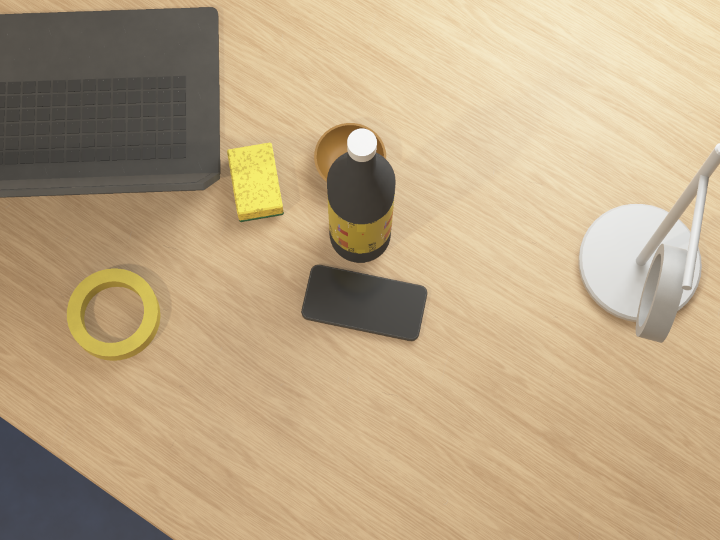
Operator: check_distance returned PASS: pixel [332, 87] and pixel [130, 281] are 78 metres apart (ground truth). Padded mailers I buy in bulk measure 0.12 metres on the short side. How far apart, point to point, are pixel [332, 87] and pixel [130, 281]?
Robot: About 0.36 metres, going by the photo. Is 78 metres a typo?
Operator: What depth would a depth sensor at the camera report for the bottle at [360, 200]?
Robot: It's about 1.43 metres away.
